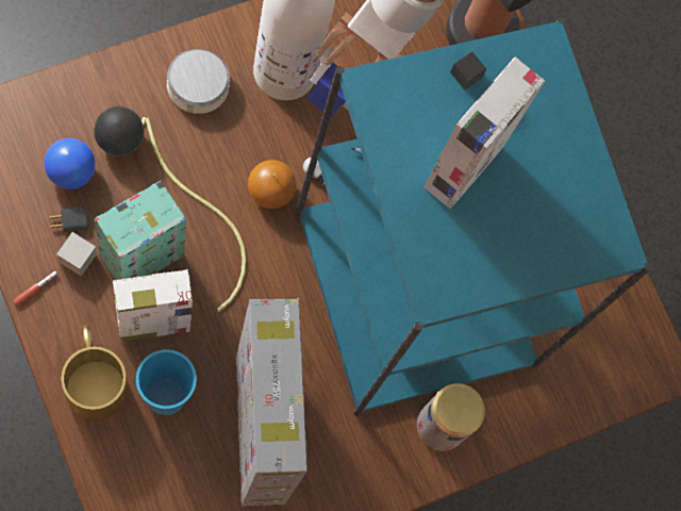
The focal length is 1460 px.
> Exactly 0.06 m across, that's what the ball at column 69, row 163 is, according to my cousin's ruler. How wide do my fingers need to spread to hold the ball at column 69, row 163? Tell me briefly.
The stated value is 0.06 m.
